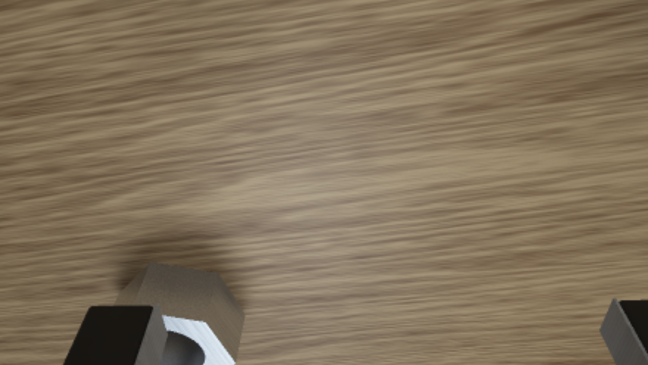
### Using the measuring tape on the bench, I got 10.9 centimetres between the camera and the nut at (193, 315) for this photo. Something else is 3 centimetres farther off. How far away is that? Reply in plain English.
Going by the figure you gave, it's 13.9 centimetres.

